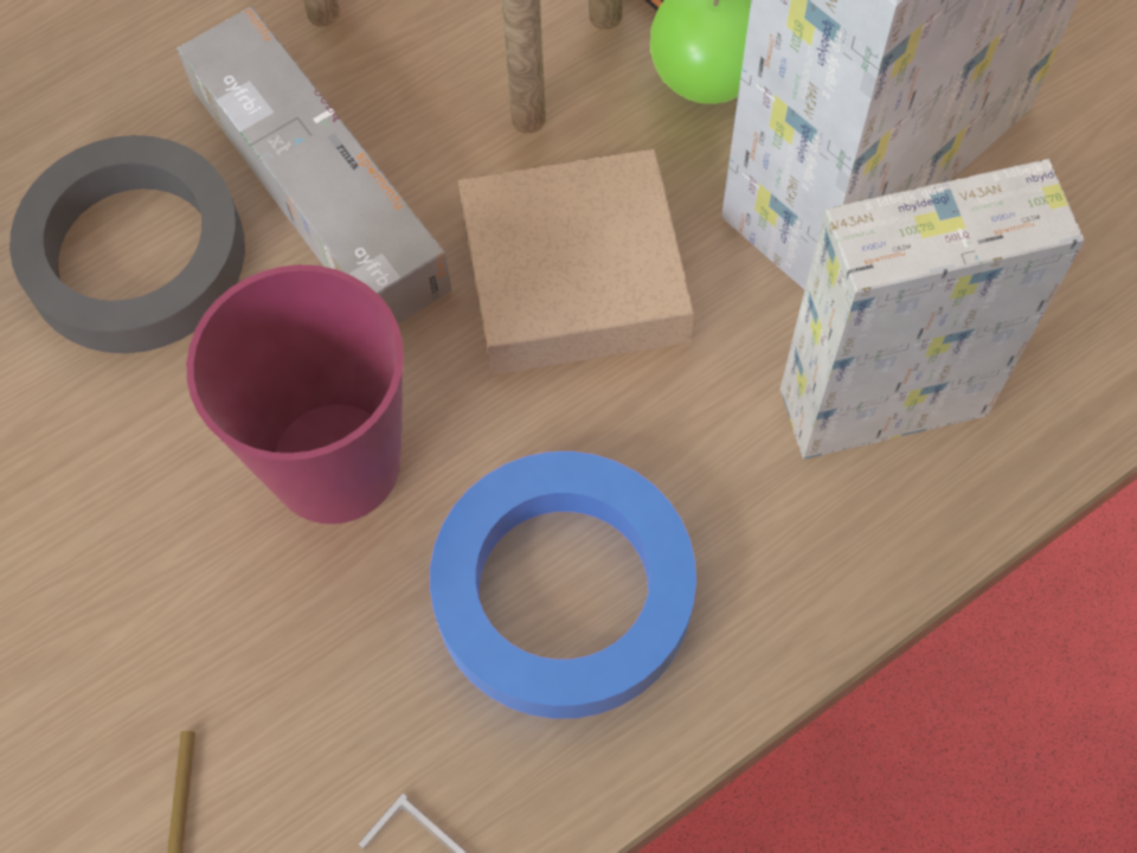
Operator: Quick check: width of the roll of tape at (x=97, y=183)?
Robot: 10.6 centimetres
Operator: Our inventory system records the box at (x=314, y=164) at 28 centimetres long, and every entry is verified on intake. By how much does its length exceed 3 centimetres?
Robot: 25 centimetres
